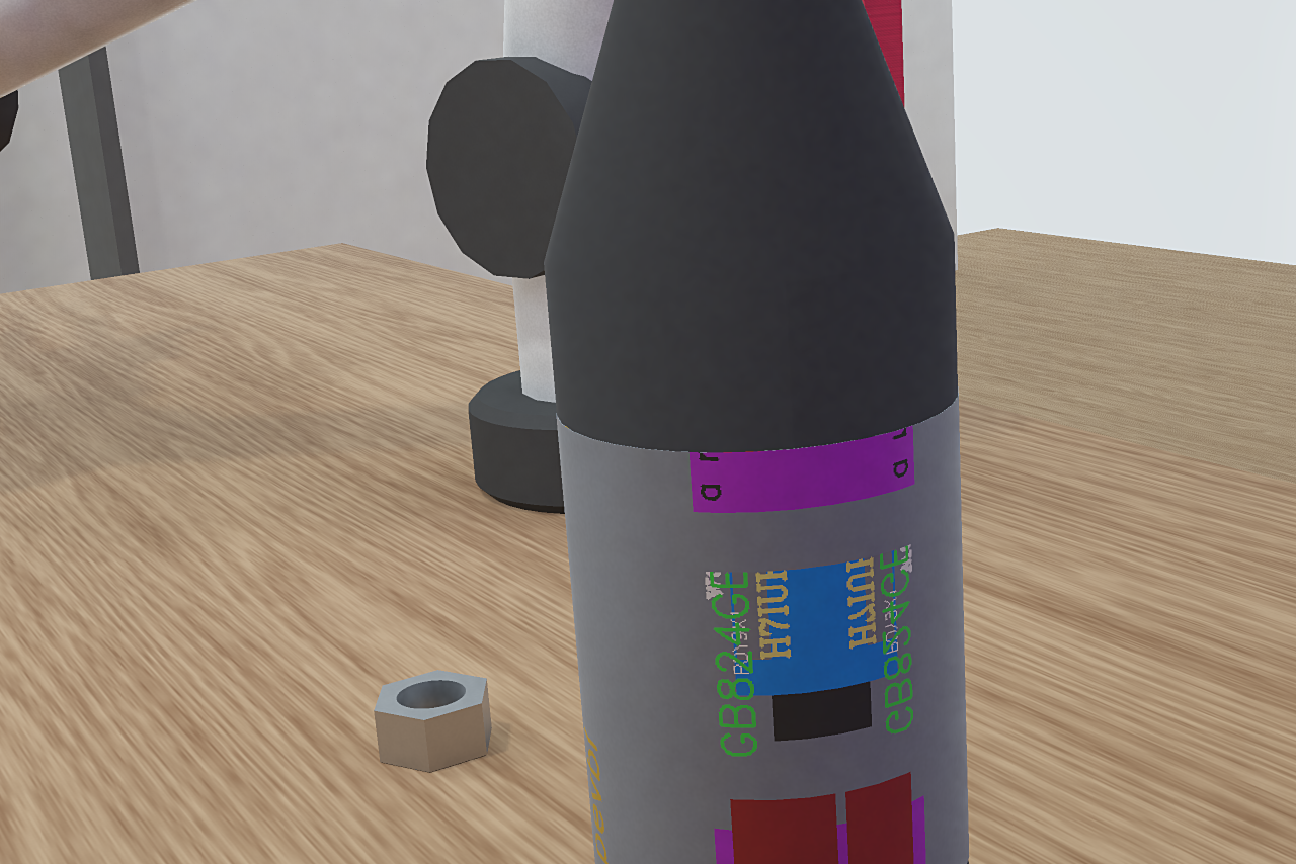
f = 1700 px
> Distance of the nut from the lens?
397 mm
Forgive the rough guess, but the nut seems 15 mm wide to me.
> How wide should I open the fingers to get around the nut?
27 mm
